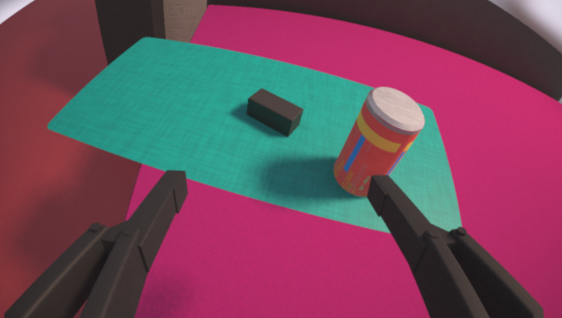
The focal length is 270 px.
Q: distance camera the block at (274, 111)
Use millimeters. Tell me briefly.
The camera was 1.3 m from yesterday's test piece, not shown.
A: It's roughly 351 millimeters from the lens.
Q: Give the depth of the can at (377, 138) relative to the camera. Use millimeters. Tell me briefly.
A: Roughly 253 millimeters.
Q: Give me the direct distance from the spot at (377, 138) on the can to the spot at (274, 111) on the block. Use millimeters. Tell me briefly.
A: Approximately 148 millimeters.
